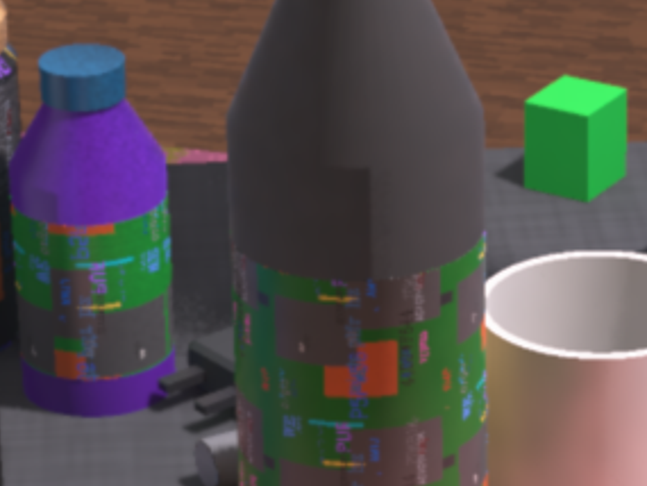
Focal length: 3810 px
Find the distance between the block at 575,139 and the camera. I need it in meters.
1.5
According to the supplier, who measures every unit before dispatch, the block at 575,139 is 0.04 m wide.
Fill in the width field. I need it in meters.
0.04
